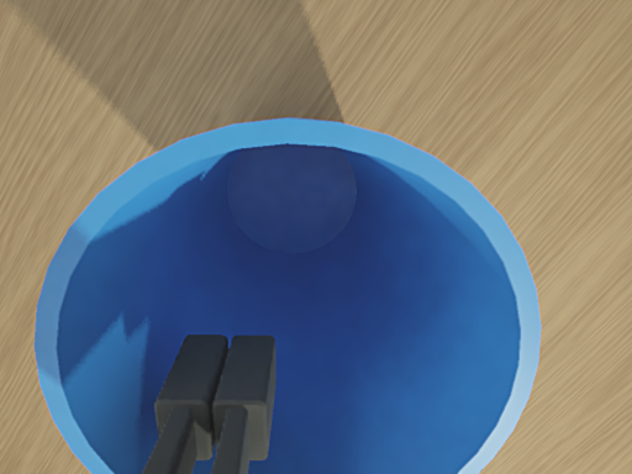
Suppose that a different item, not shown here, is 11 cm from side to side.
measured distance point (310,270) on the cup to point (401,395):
7 cm
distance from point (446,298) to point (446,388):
1.8 cm
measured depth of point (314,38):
15.4 cm
